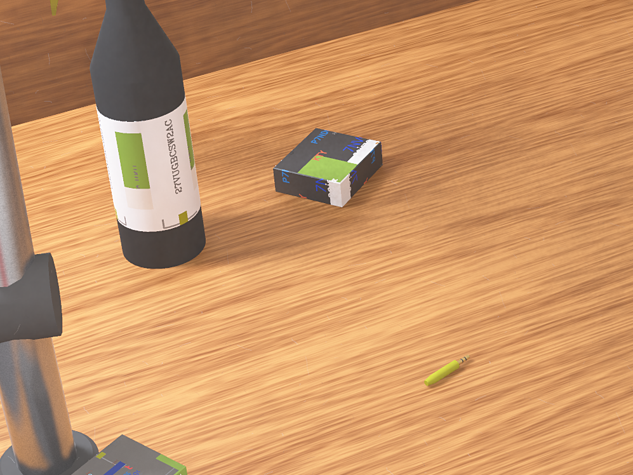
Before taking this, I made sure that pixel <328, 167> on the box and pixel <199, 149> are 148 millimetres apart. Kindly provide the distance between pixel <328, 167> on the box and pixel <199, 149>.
148 millimetres
